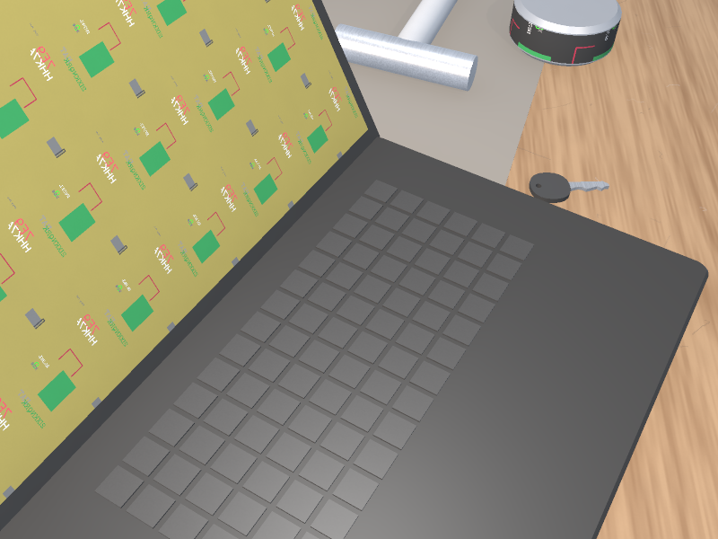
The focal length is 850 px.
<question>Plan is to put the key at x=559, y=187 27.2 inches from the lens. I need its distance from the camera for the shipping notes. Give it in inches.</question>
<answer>22.4</answer>
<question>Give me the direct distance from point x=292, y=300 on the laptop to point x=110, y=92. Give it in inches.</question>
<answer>5.8</answer>
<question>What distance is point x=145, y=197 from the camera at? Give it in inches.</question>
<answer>17.3</answer>
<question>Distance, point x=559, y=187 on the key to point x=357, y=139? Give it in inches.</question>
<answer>5.5</answer>
